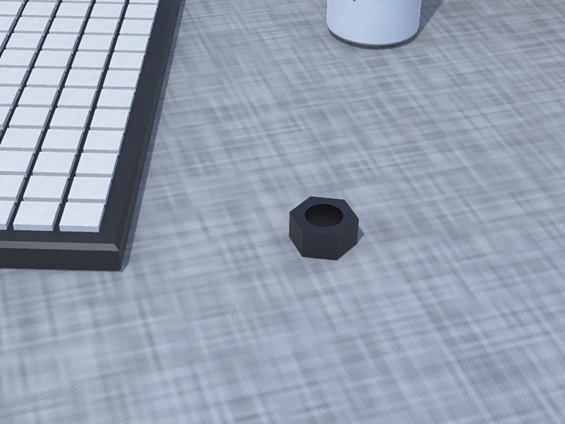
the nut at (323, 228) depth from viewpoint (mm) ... 446
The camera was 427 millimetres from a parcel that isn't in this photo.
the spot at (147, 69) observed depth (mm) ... 552
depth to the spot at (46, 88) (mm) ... 529
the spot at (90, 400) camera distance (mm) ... 385
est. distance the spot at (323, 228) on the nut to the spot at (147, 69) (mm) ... 158
